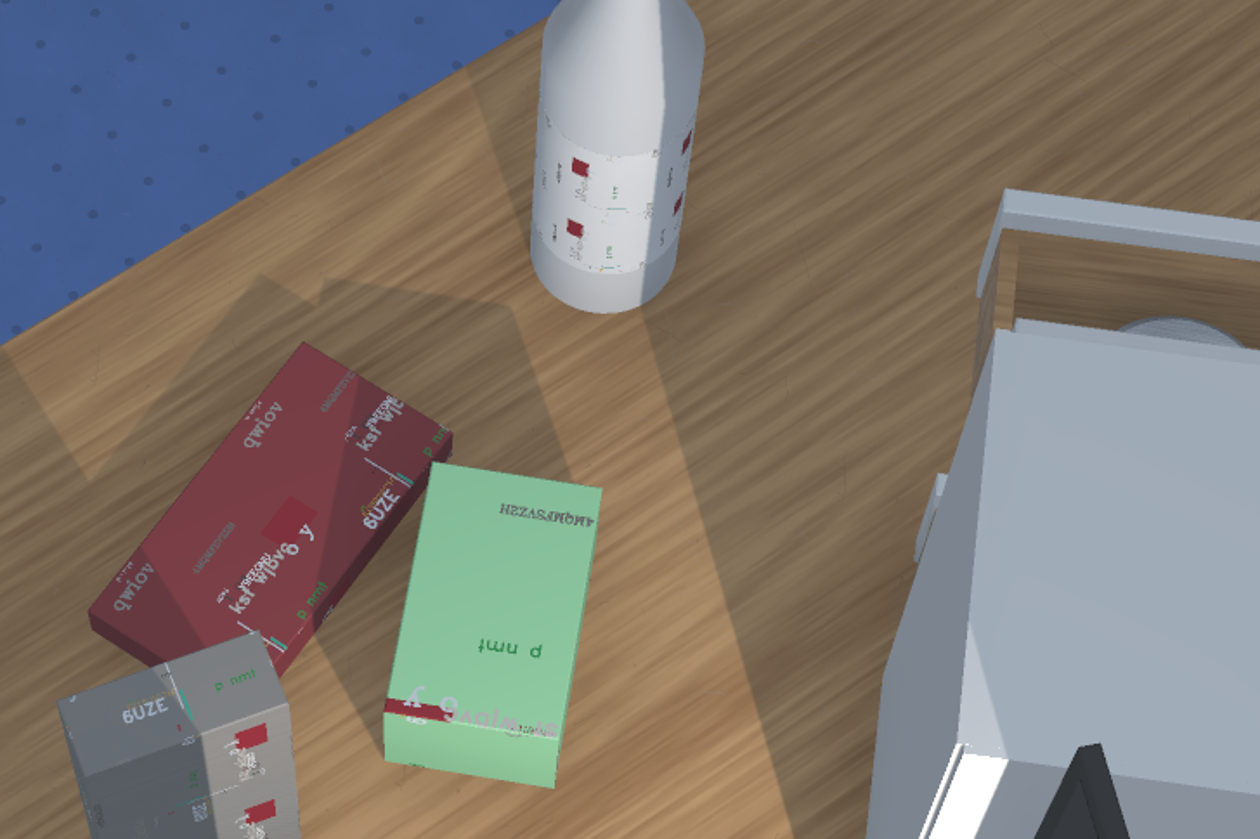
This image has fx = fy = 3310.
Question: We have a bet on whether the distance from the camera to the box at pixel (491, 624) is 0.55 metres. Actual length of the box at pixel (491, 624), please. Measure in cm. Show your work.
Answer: Depth ≈ 159.0 cm
Edges: (464, 774), (515, 475)
Apparent size = √((515 - 464)² + (774 - 475)²) = 303 px
True size = depth × apparent size / focal length = 159.0 × 303 / 3310 = 14.6 cm
